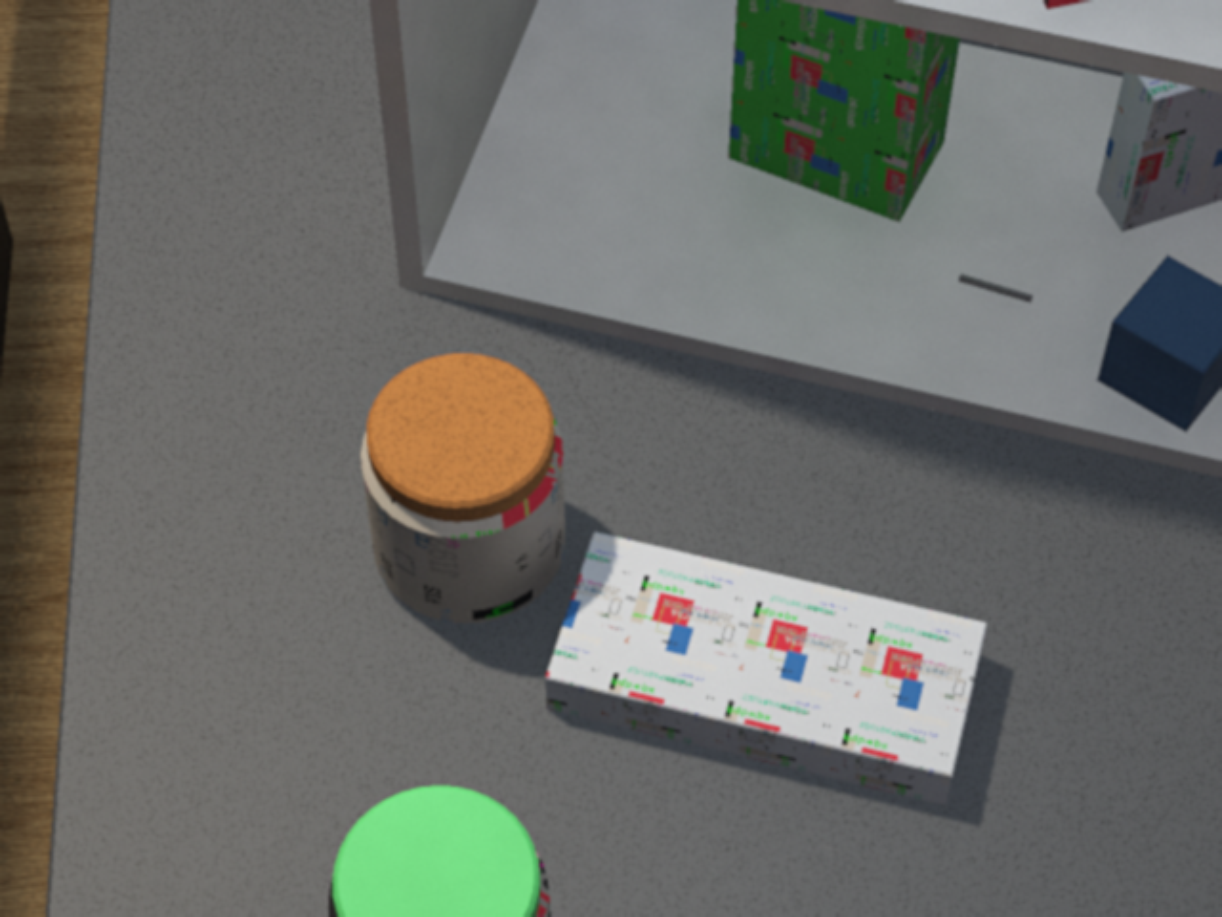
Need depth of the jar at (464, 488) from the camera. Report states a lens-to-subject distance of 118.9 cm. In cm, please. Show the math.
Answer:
Depth = 118.9 cm, as given
There's nothing to calculate: the depth is 118.9 cm.
